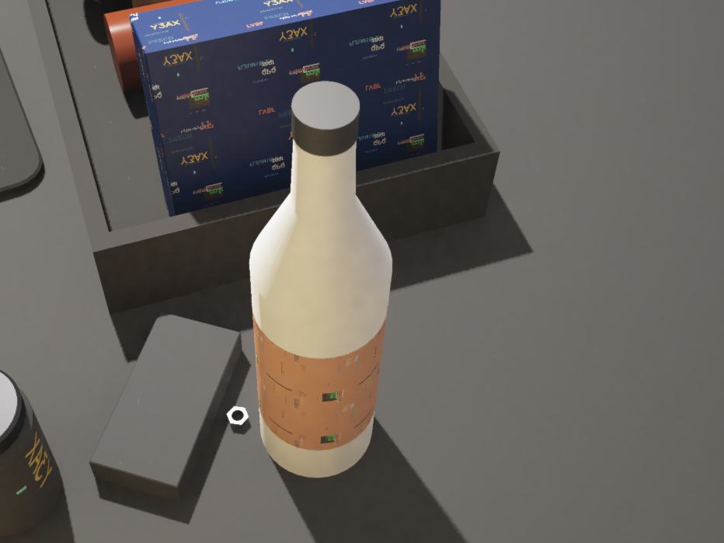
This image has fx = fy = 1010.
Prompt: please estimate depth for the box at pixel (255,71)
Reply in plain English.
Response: I'd estimate 671mm.

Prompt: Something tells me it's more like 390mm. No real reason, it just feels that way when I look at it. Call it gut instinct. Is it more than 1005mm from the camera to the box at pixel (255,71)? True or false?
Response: false

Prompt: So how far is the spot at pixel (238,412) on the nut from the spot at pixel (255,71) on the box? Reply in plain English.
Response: About 230mm.

